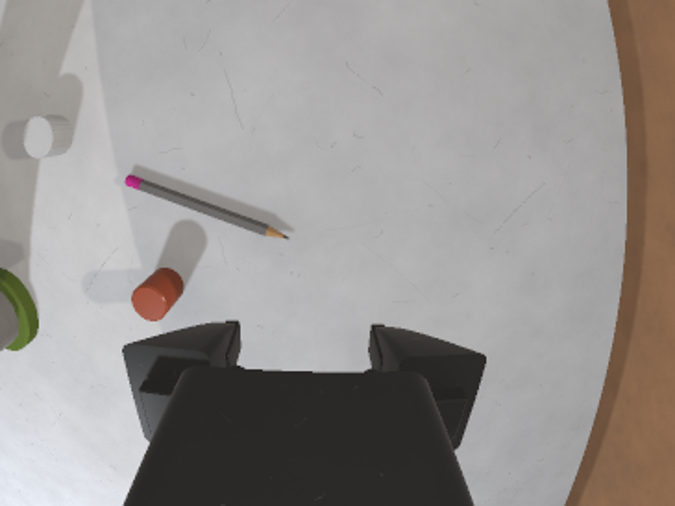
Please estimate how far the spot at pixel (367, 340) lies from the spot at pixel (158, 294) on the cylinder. 17.1 centimeters
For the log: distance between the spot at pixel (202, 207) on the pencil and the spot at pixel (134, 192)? 6.3 centimeters
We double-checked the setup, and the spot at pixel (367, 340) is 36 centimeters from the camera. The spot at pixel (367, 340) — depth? 36 centimeters
